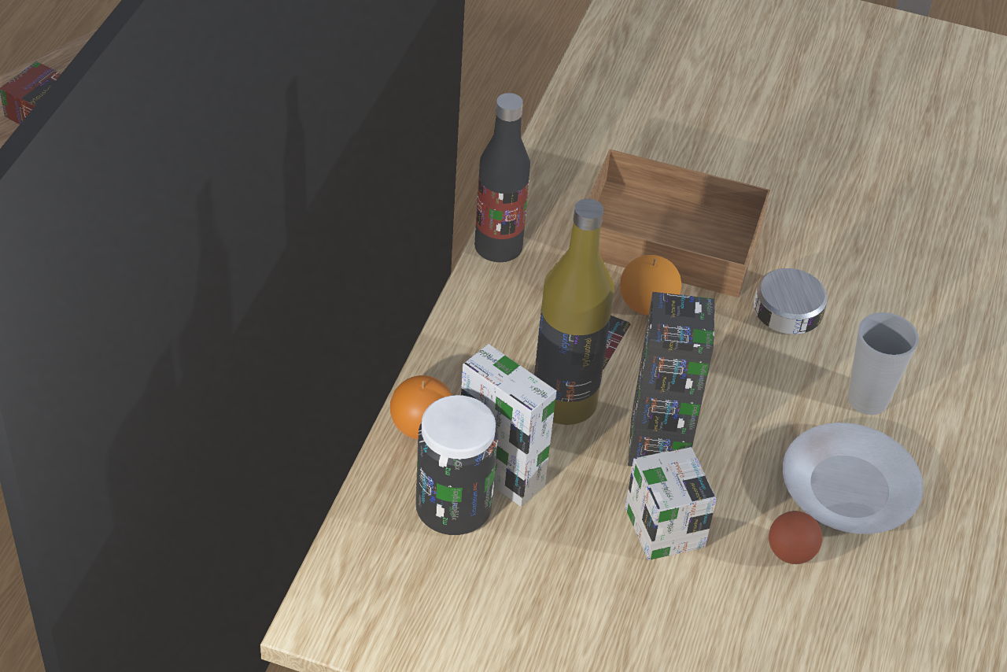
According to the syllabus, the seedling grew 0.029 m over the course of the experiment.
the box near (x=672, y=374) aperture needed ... 0.07 m.
